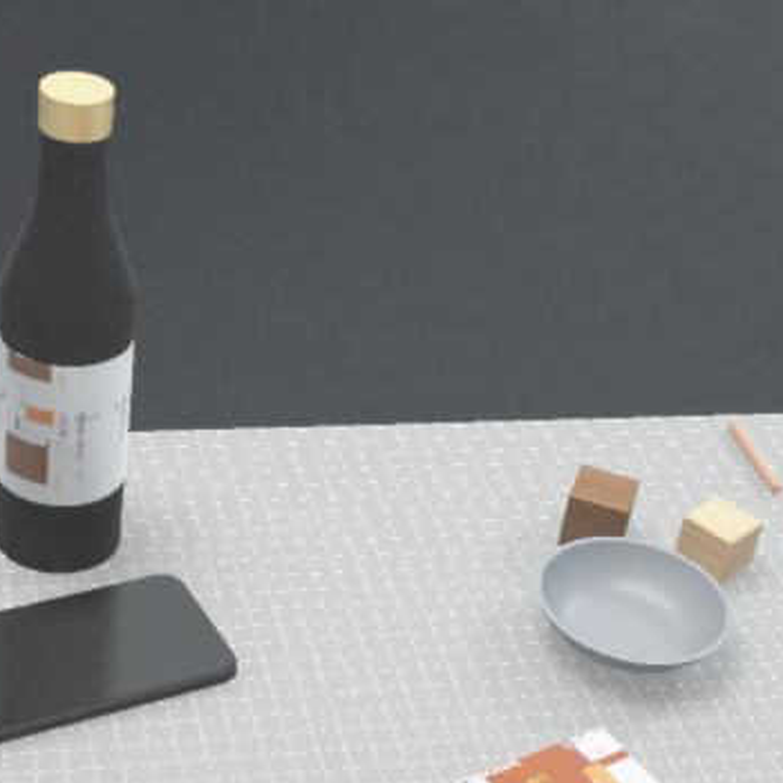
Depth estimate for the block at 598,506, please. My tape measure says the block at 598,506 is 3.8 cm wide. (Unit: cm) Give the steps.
Physical size = 3.8 cm (given)
Opposite edges: (569, 503), (627, 519)
Size in pixels = √((627 − 569)² + (519 − 503)²) = 60 px
Focal length ≈ 1910 px
Distance from the camera = focal length × physical size ÷ size in pixels = 1910 × 3.8 ÷ 60 = 121.0 cm
